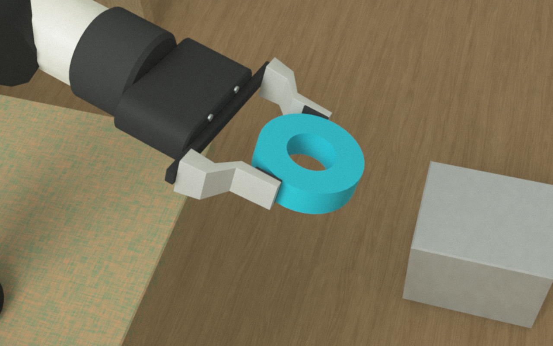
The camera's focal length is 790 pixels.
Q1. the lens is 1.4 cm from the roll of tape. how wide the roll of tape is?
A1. About 6.6 cm

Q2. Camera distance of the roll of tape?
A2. About 50.2 cm, going by the photo. Is 1.4 cm a typo?

